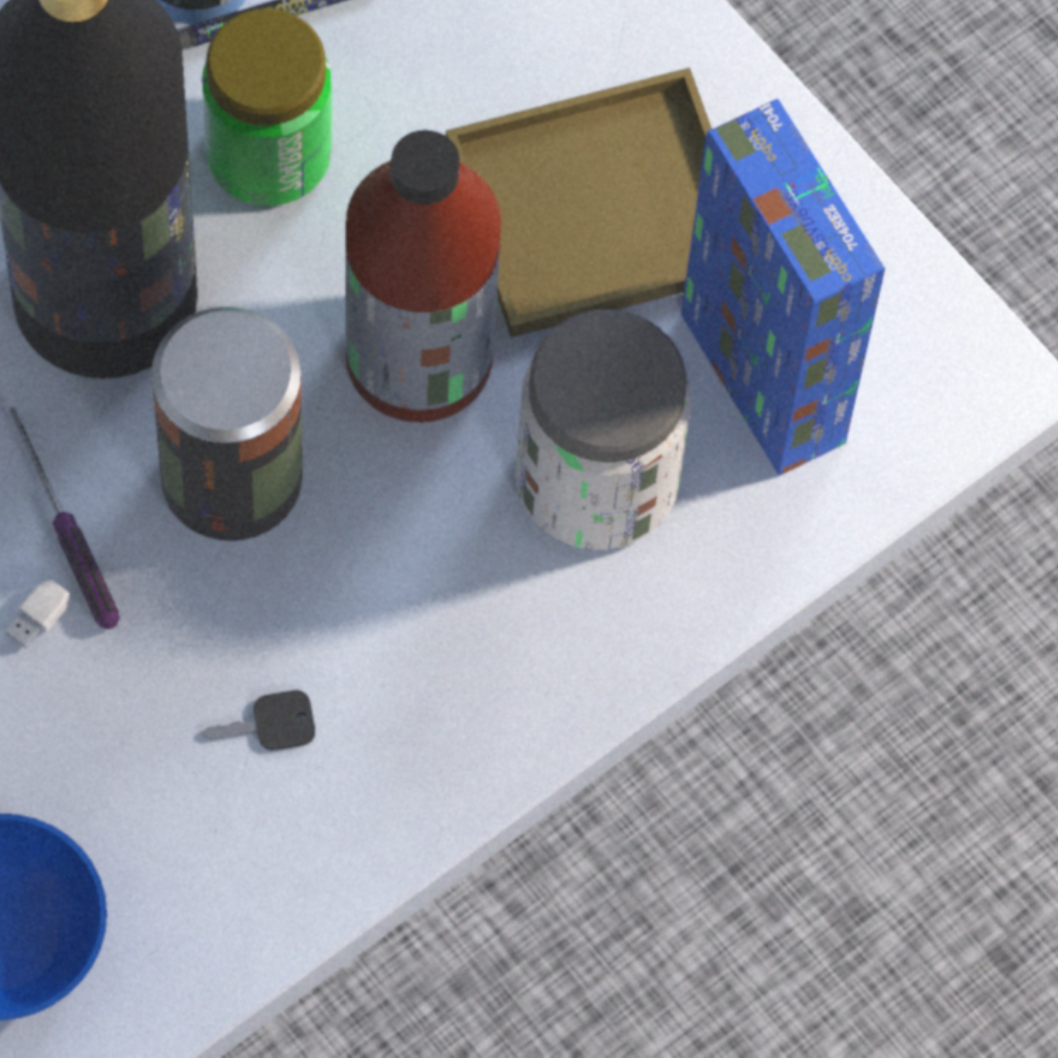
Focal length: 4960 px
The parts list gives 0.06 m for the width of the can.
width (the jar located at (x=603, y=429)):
0.07 m
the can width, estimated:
0.06 m
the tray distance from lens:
2.21 m
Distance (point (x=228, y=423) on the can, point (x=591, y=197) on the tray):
0.25 m
